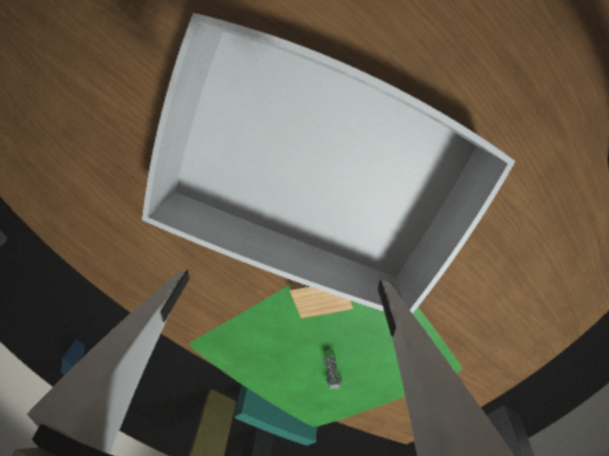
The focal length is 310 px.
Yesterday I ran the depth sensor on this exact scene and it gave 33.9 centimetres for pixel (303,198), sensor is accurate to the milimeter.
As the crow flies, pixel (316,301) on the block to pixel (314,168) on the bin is 15.7 centimetres.
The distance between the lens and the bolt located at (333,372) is 45.6 centimetres.
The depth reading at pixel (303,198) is 33.9 centimetres.
